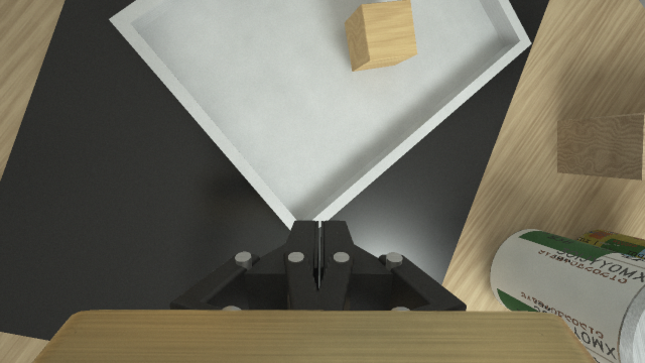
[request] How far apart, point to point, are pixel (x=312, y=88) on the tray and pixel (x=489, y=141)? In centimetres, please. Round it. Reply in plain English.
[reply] In the real scene, pixel (x=312, y=88) on the tray and pixel (x=489, y=141) are separated by 15 cm, point to point.
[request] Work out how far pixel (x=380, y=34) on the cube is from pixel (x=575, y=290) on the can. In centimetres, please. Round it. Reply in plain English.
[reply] The straight-line distance between pixel (x=380, y=34) on the cube and pixel (x=575, y=290) on the can is 21 cm.
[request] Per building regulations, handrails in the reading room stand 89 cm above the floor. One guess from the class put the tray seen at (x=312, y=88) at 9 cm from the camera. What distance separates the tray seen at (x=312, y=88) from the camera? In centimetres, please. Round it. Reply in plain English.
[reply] The range from the camera to the tray seen at (x=312, y=88) is 24 cm.
